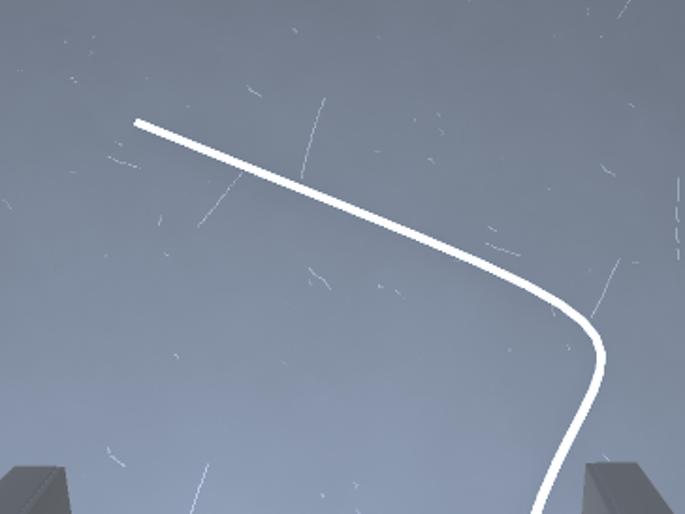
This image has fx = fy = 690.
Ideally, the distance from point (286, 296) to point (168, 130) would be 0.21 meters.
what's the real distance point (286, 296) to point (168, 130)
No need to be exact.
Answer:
0.13 meters.
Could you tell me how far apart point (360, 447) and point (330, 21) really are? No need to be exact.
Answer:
0.28 meters.
